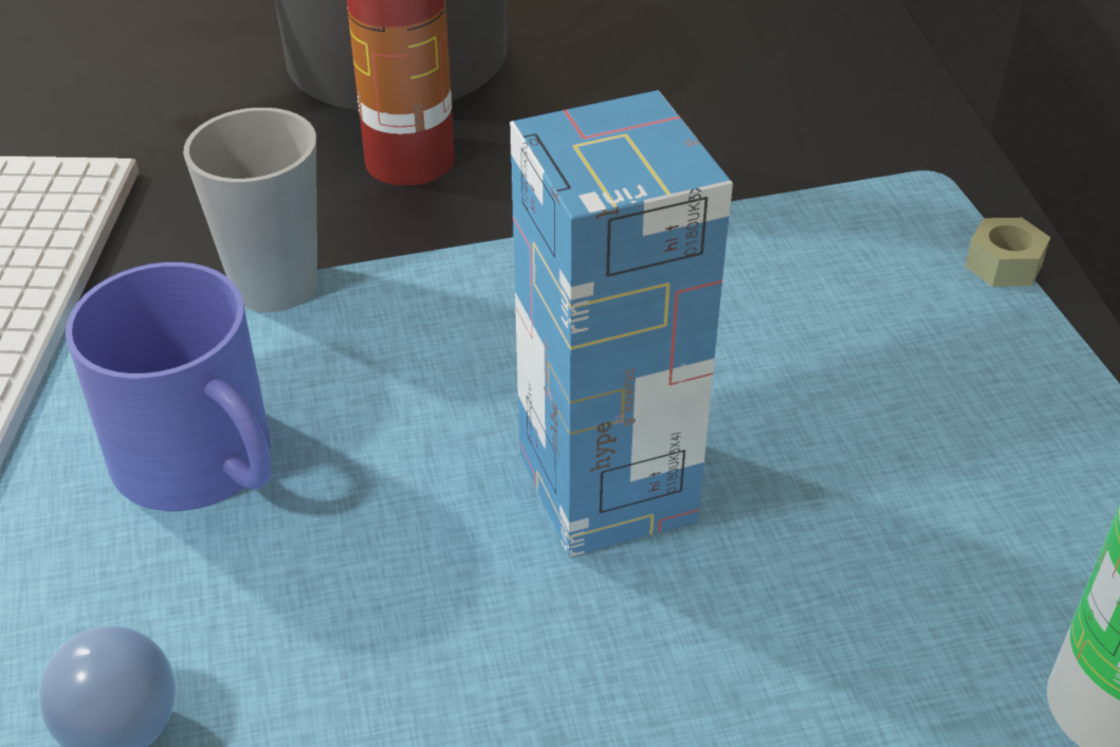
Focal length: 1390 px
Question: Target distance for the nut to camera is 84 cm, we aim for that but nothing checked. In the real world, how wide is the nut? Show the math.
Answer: Distance ≈ 79.5 cm
Edge pixels: (973, 235), (1039, 268)
Size in the image = sqrt((1039 - 973)^2 + (268 - 235)^2) = 74 px
Actual size = distance * size in the image / focal length = 79.5 * 74 / 1390 = 4.2 cm
